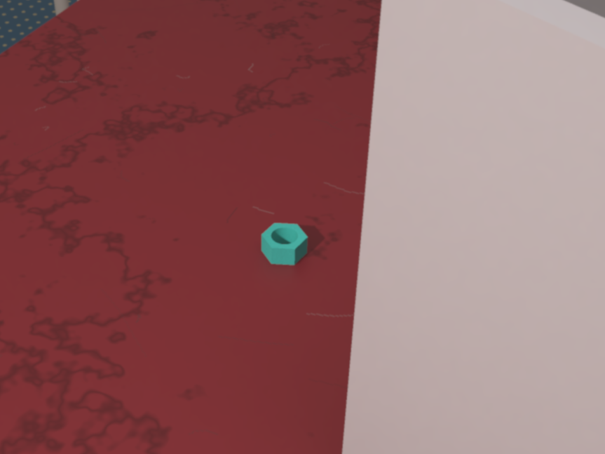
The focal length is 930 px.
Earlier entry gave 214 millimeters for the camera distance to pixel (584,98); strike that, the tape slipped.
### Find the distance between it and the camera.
162 millimeters

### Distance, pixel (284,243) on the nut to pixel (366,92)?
132 millimeters

